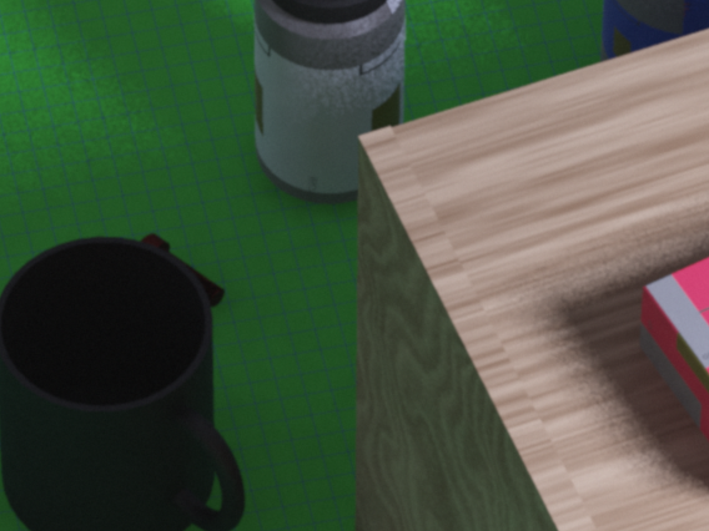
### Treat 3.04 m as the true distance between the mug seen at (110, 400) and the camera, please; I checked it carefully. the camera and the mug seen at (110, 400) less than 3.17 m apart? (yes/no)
yes

